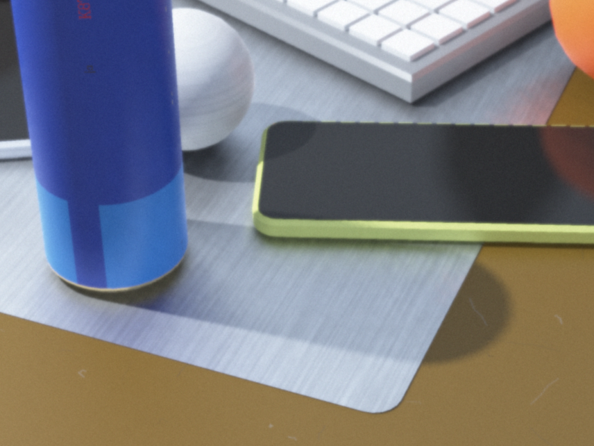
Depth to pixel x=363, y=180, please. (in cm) around 62.4 centimeters
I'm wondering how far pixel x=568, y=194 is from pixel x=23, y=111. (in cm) around 22.7 centimeters
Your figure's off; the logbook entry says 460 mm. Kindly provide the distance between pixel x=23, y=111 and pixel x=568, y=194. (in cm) 46 centimeters
